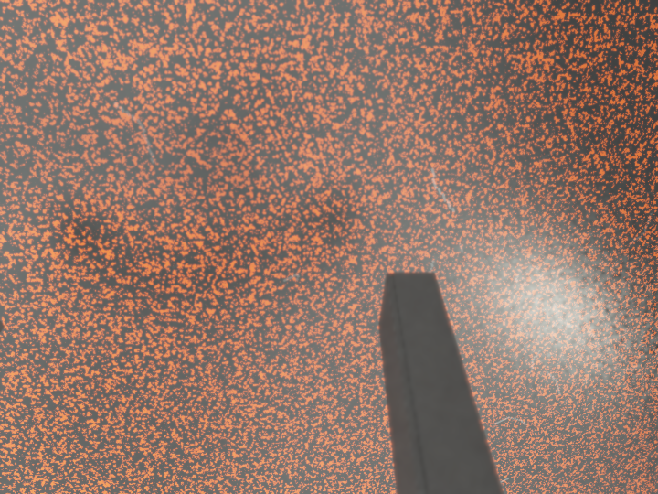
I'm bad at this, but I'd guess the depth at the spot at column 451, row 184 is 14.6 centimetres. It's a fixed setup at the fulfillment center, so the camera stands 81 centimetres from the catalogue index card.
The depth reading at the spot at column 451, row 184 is 13 centimetres.
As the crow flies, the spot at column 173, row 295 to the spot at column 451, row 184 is 9.2 centimetres.
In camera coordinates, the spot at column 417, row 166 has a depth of 12.6 centimetres.
